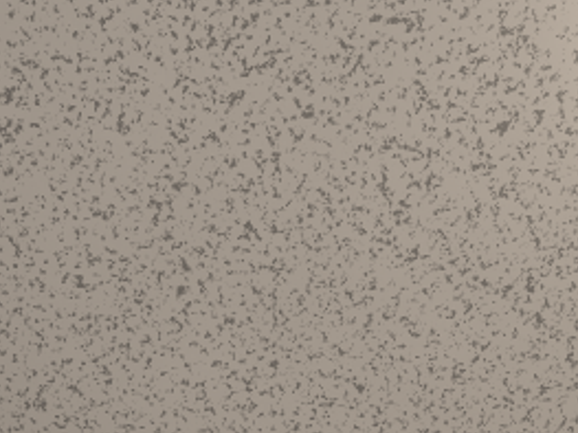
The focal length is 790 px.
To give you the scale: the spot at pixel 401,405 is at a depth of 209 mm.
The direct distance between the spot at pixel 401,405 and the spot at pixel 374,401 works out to 7 mm.
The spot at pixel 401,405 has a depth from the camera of 209 mm.
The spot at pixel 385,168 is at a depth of 192 mm.
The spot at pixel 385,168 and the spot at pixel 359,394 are 60 mm apart.
